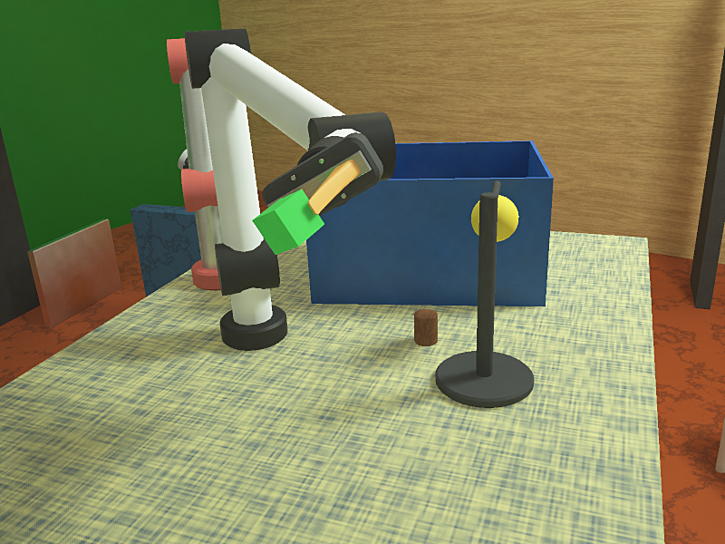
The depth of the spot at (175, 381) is 946 millimetres.
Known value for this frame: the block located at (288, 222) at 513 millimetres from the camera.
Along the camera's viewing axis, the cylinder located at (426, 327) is 955 millimetres out.
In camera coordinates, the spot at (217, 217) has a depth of 1168 millimetres.
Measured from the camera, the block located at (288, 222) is 513 millimetres away.
